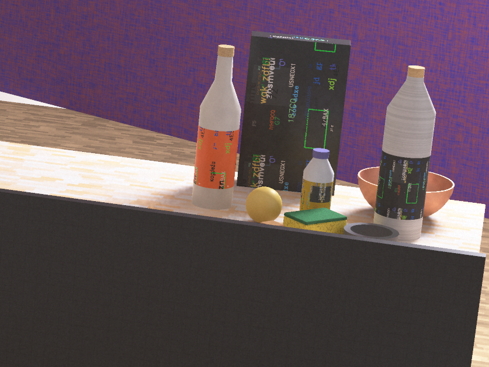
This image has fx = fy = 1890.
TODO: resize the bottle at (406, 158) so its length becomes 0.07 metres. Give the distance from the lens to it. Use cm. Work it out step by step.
Actual span ≈ 29.7 cm
Edges: (396, 229), (417, 65)
Span in the image = √((417 − 396)² + (229 − 65)²) = 165 px
Distance = focal length × actual span / span in the image = 1890 × 29.7 / 165 = 340.2 cm
